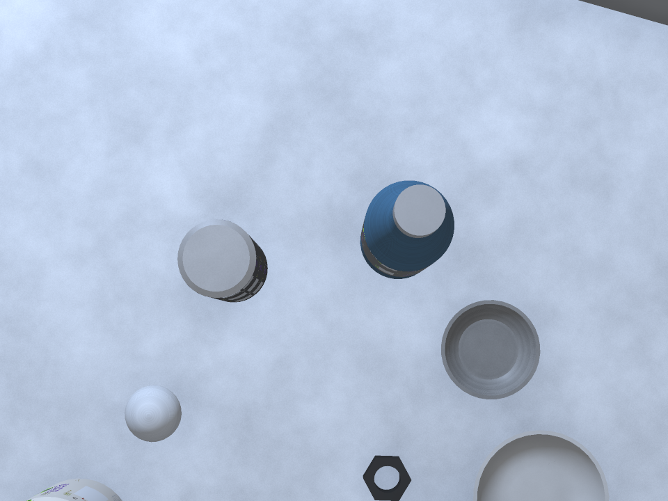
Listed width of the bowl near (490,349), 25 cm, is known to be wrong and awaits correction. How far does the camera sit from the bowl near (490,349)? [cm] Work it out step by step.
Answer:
Real size: about 7.6 cm
Endpoints: (441, 349), (539, 349)
Size in the image = 539 - 441 = 98 px
Focal length: about 1110 px
Distance = focal length * real size / size in the image = 1110 * 7.6 / 98 = 86.1 cm
